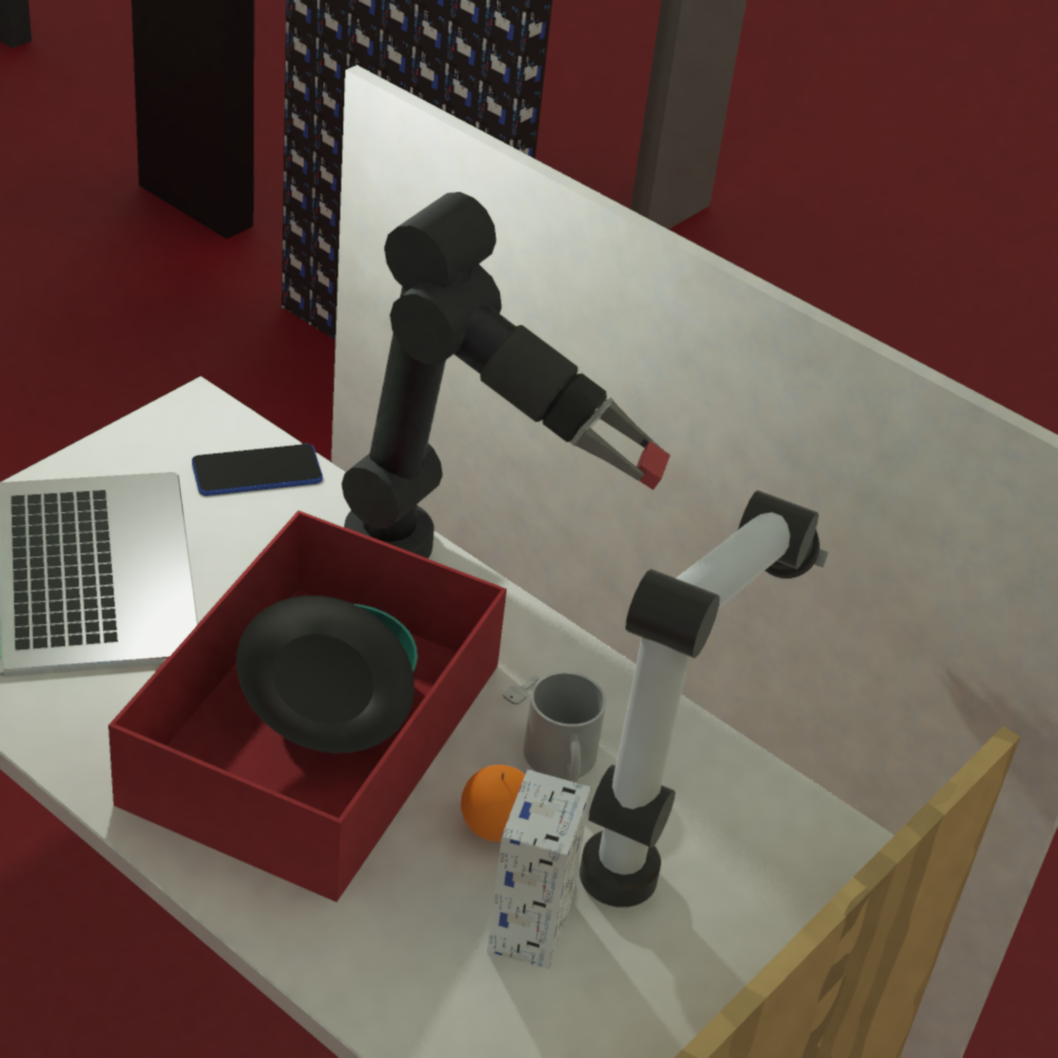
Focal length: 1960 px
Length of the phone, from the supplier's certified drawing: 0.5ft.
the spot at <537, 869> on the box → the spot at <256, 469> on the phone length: 2.6ft
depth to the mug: 6.7ft
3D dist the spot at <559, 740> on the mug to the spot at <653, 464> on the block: 1ft
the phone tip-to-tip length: 0.5ft
